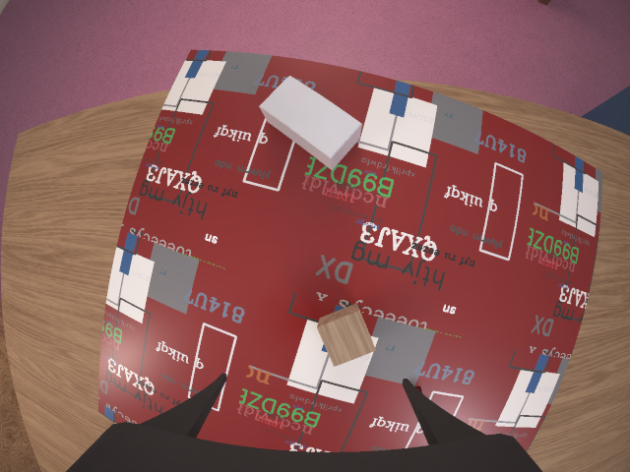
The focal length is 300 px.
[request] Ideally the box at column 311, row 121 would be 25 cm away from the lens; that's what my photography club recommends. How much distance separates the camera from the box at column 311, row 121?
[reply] 19.1 cm
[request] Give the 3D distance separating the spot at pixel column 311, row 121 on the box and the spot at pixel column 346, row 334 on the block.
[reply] 14.3 cm
